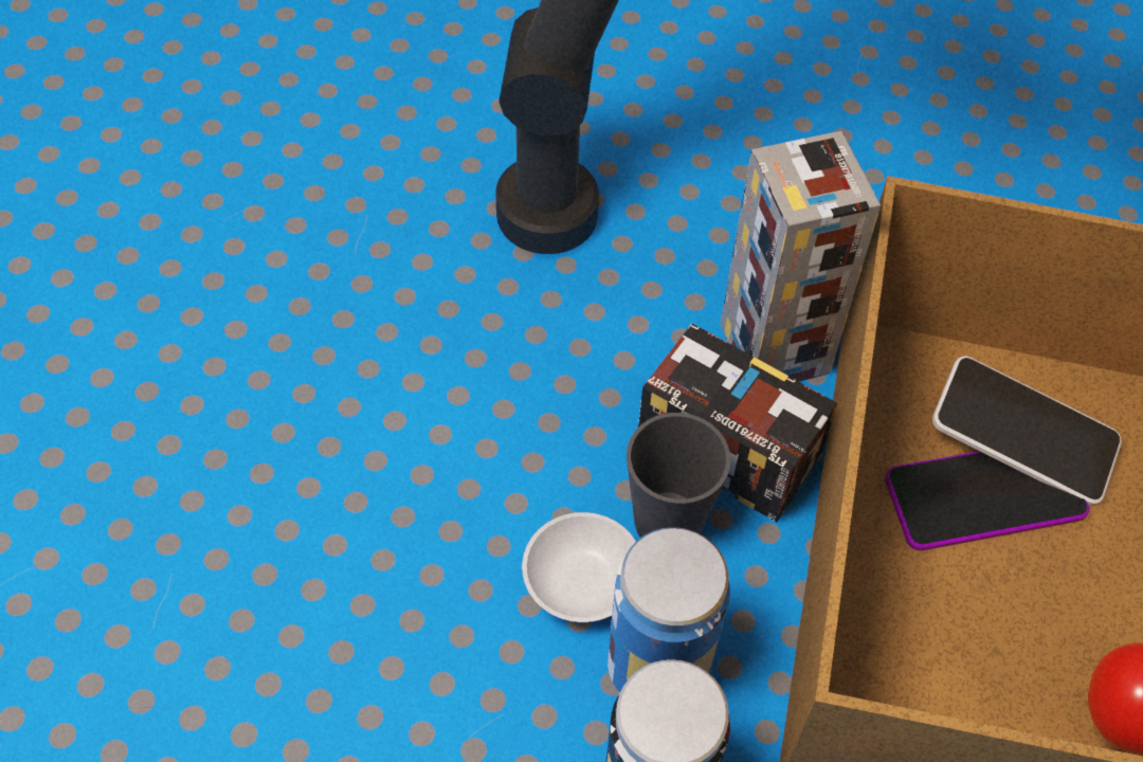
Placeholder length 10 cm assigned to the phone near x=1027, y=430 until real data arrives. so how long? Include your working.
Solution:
Distance from the camera ≈ 111.6 cm
Edges: (944, 388), (1111, 472)
Apparent size = sqrt((1111 - 944)^2 + (472 - 388)^2) = 187 px
Focal length ≈ 1470 px
Real size = distance from the camera * apparent size / focal length = 111.6 * 187 / 1470 = 14.2 cm
